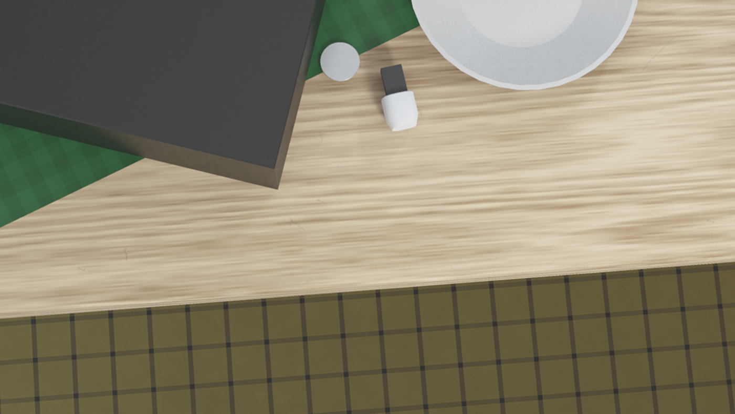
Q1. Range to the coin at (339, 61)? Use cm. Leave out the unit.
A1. 91.6

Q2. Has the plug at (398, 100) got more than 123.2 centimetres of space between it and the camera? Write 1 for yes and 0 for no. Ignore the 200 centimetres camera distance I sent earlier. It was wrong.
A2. 0

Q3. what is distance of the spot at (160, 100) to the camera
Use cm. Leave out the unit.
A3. 83.7

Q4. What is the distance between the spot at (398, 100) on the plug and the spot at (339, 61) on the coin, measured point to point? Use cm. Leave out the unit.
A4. 4.8

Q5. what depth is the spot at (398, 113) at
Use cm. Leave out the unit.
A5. 89.5

